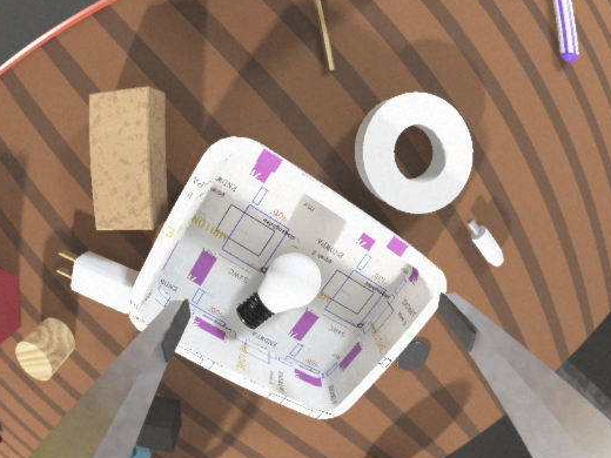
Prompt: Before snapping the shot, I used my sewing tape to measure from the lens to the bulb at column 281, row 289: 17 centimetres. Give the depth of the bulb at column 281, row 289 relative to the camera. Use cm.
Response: 17 centimetres, going by the figure you gave.

